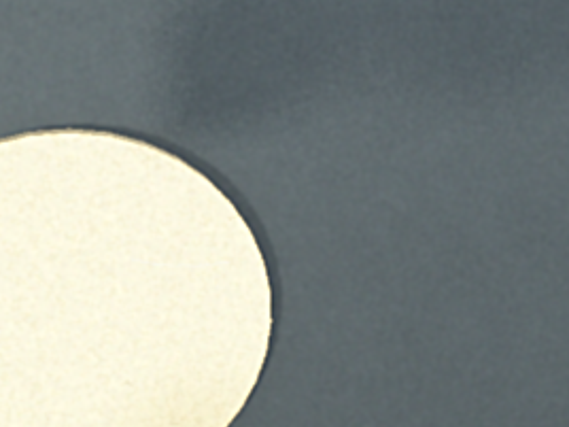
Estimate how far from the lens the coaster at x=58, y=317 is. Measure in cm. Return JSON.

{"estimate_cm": 20.4}

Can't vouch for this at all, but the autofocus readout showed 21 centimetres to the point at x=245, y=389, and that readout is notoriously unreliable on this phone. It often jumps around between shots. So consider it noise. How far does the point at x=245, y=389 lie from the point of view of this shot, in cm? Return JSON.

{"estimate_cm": 22.1}

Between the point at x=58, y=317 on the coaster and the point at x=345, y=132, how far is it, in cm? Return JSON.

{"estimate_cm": 7.5}

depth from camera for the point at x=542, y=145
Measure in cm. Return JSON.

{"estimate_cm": 22.4}

